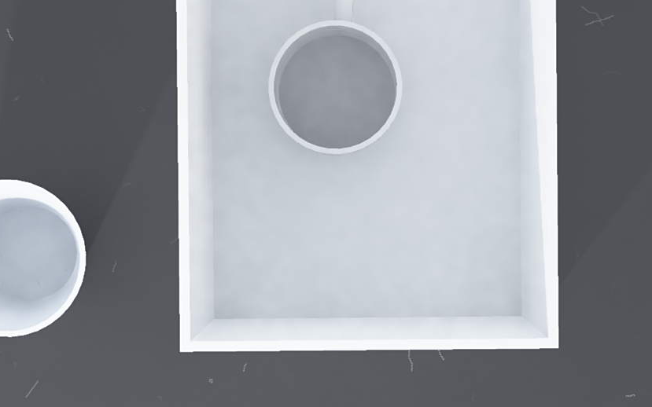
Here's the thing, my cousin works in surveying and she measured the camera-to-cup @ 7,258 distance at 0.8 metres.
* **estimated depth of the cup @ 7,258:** 0.8 metres
